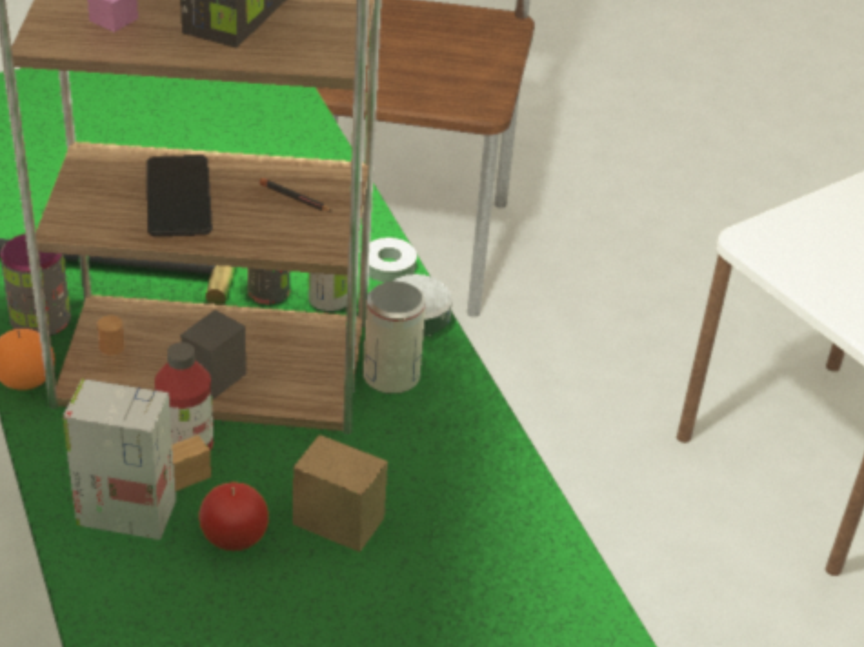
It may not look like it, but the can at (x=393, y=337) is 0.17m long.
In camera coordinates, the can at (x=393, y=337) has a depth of 2.38m.
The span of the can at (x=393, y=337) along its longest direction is 0.17m.
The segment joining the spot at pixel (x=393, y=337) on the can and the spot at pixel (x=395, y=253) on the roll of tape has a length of 0.35m.
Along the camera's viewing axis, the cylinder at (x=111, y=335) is 2.48m out.
